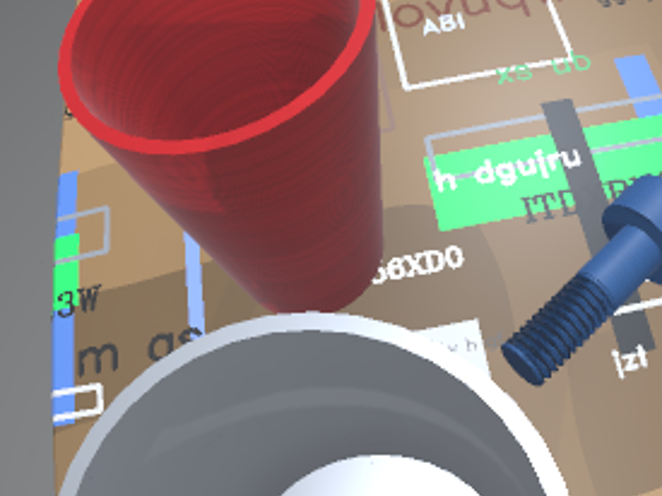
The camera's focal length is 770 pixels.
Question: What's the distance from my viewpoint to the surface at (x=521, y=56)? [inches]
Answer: The depth is 10.4 inches.

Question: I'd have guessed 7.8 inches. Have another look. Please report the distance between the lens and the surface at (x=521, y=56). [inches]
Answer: I'd say 10.4 inches.

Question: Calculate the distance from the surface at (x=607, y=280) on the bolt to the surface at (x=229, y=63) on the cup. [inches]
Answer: I get 4.6 inches.

